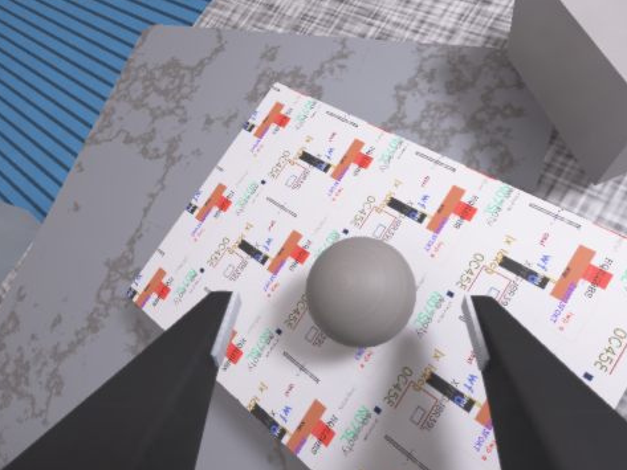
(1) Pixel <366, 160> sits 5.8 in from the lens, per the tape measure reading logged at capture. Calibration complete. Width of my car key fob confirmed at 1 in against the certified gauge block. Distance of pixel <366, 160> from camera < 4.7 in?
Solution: No
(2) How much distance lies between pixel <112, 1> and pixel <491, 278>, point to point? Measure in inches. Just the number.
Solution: 62
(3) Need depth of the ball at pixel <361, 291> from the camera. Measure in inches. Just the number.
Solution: 3.8
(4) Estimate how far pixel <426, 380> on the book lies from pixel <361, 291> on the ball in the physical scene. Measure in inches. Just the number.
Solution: 1.7
